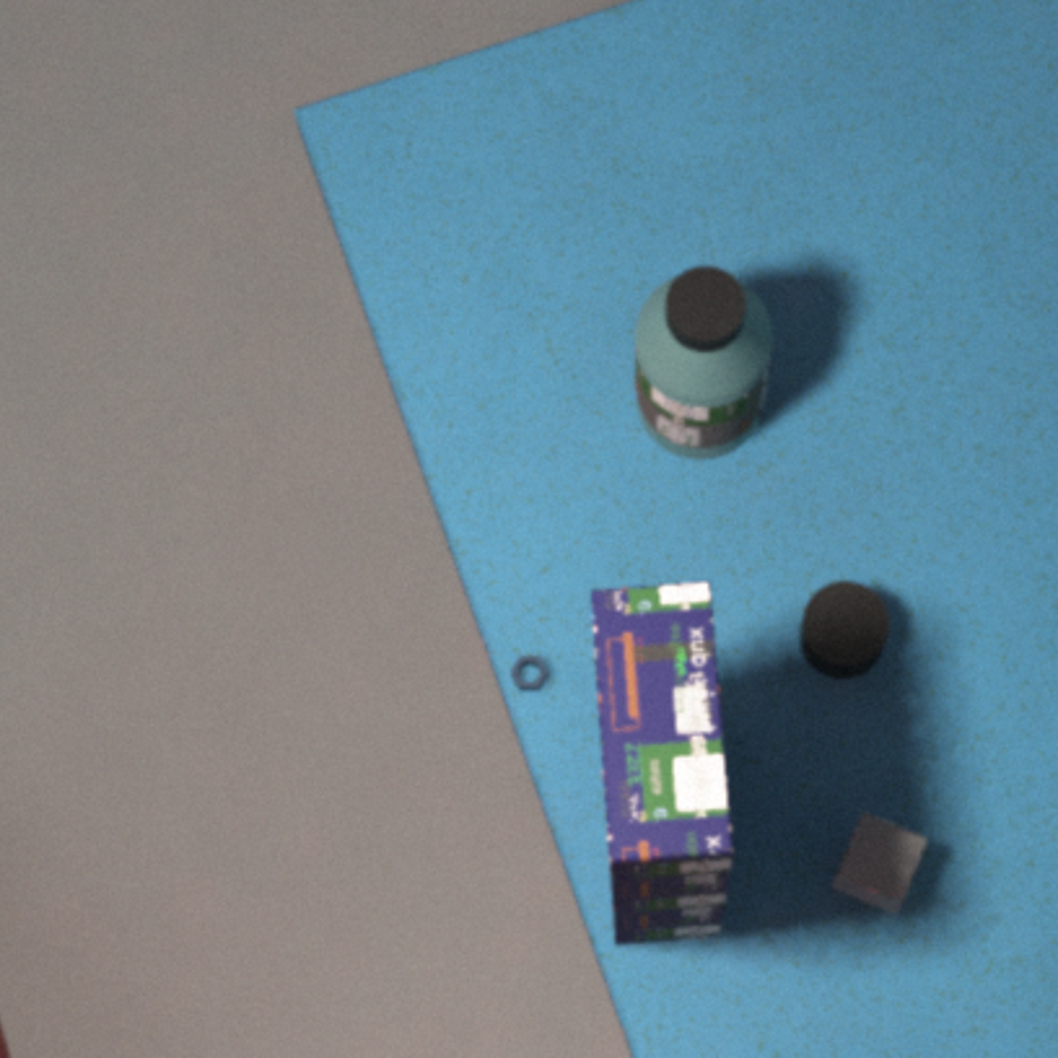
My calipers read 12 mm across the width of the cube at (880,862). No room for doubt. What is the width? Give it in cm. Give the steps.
Actual size ≈ 1.2 cm, as given
No estimate is needed, so the answer is 1.2 cm.
